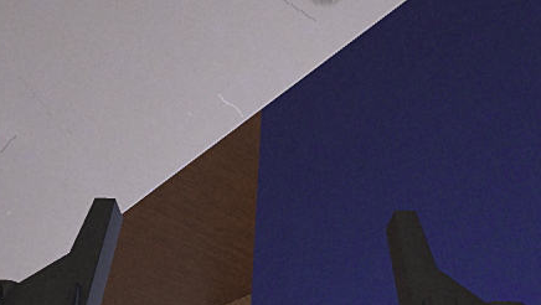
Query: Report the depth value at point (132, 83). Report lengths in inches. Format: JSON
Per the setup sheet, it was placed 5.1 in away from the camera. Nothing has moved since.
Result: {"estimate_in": 5.1}
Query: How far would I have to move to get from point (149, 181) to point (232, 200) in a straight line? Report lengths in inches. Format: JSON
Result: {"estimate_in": 44.8}
